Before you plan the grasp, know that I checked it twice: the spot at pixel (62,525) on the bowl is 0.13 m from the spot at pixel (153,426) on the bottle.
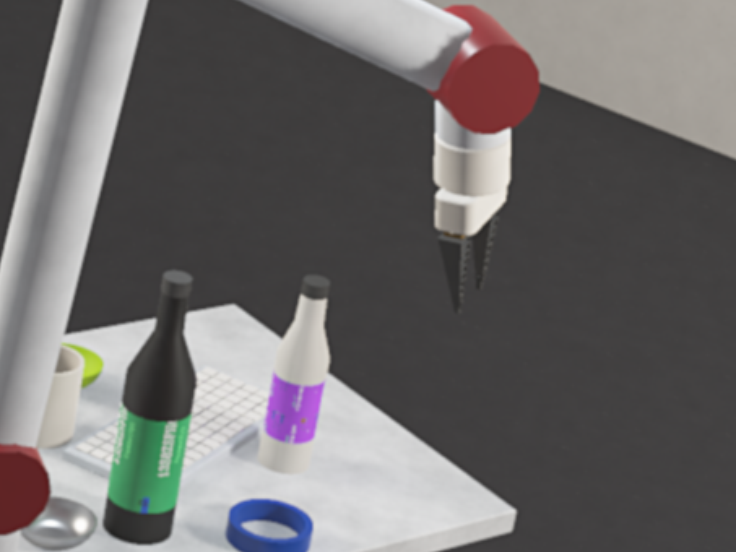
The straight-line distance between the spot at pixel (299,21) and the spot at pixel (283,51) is 2.99 m.
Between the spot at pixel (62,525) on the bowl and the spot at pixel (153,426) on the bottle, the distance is 0.13 m.
